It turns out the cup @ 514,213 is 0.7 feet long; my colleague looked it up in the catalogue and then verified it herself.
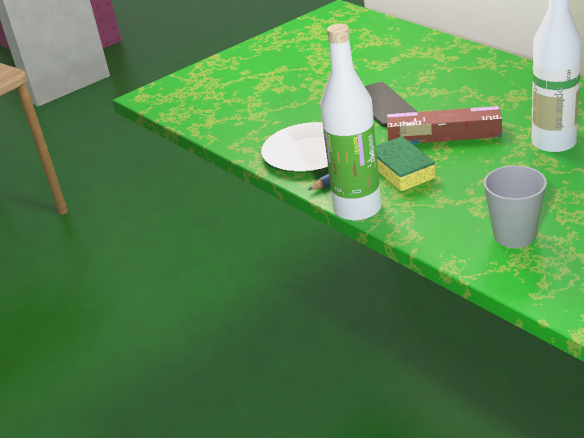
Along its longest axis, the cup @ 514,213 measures 0.7 feet.
